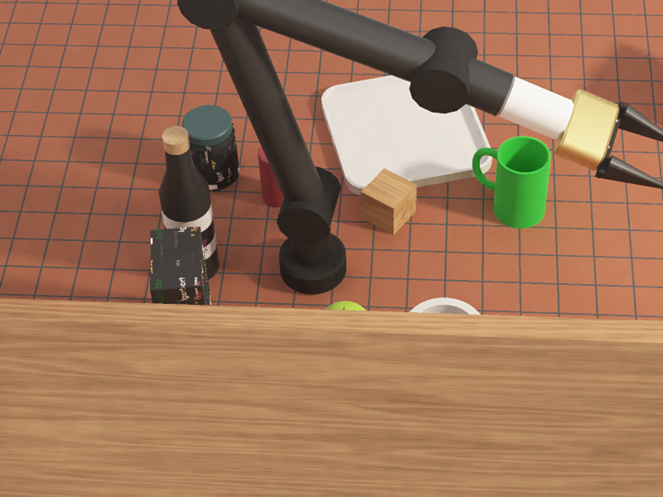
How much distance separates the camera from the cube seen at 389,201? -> around 190.4 cm
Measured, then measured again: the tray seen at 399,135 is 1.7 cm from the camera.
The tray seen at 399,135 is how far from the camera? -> I think there's been a mix-up: it looks like 204.6 cm, not 1.7 cm.
